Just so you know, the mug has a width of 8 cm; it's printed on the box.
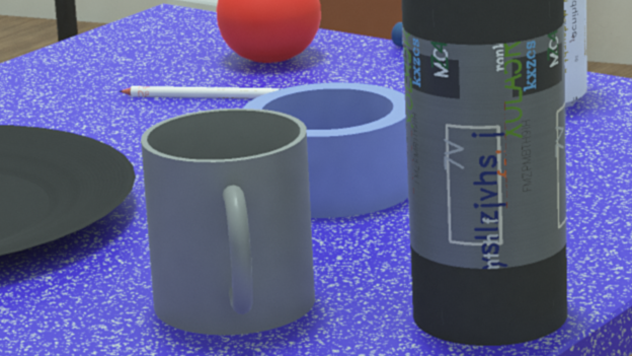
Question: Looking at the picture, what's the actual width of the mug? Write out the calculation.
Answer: Real size = 8.0 cm (as stated)
No estimate is needed, so the answer is 8.0 cm.
